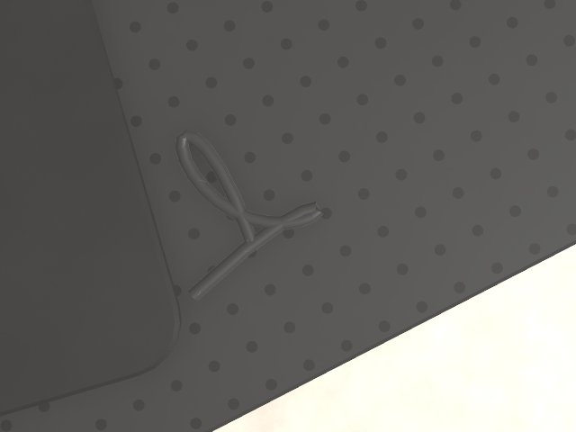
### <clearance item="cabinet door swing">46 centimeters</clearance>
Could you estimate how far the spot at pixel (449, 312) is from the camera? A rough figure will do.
119 centimeters, roughly.

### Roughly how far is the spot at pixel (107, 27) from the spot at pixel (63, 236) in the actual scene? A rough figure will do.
It comes to 10 centimeters.

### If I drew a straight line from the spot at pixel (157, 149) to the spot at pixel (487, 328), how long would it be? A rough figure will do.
Approximately 92 centimeters.

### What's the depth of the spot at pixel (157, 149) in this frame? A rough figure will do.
About 37 centimeters.

